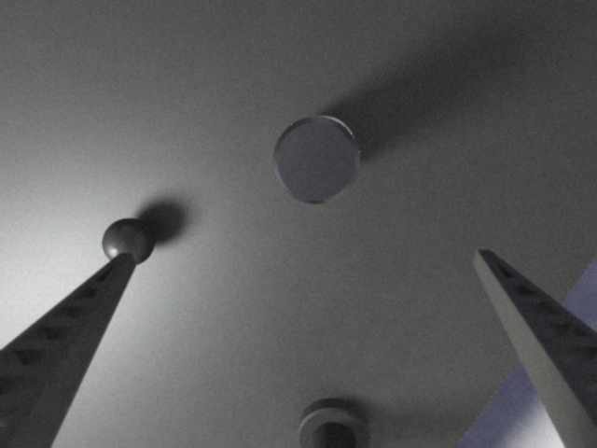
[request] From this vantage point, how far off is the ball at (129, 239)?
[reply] 41.1 cm
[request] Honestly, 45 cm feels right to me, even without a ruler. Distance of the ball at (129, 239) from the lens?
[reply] 41.1 cm
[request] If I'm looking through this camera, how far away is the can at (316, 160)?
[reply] 29.6 cm
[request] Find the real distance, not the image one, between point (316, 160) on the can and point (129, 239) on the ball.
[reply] 23 cm
